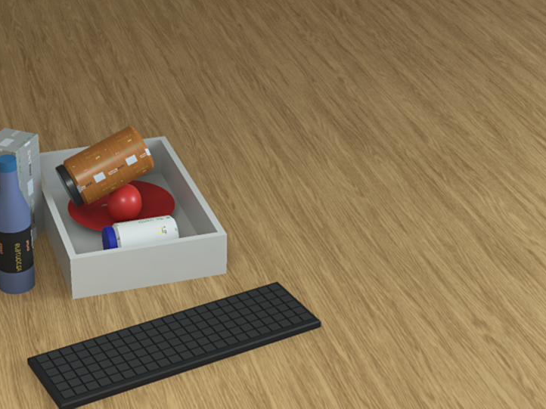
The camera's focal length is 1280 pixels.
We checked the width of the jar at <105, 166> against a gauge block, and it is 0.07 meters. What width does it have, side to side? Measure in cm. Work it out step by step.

Real size = 7.0 cm (your figure)
Answer: 7.0 cm
